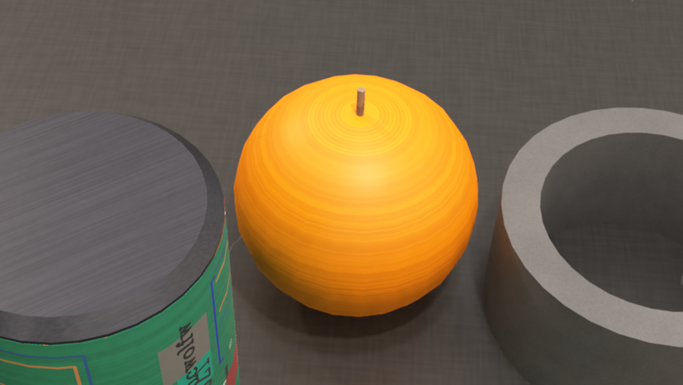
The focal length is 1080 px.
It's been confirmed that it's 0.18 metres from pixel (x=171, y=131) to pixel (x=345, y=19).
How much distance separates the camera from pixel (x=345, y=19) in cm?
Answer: 40.4 centimeters
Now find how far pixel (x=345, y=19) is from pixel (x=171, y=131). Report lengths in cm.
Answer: 18 centimeters
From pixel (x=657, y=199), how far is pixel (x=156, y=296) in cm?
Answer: 18.1 centimeters
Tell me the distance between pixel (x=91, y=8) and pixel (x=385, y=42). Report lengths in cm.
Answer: 11.1 centimeters
